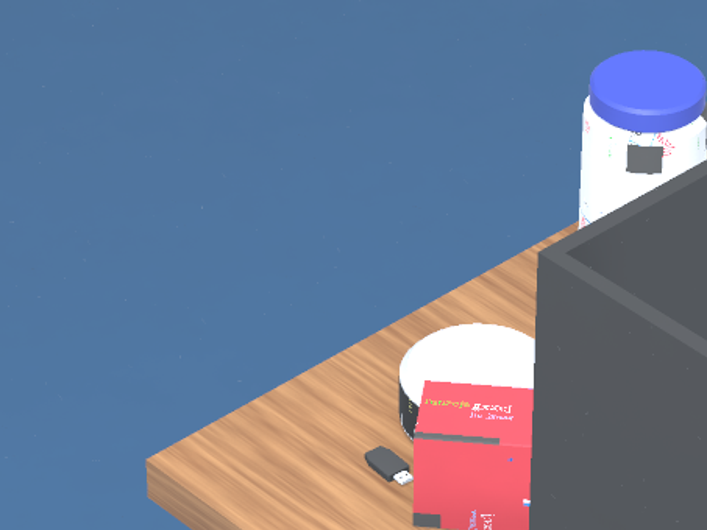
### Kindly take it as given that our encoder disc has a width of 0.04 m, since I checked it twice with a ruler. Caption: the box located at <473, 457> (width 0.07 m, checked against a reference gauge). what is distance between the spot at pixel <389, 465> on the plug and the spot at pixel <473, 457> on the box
0.09 m

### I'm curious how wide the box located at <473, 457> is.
0.07 m

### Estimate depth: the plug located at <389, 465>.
2.19 m

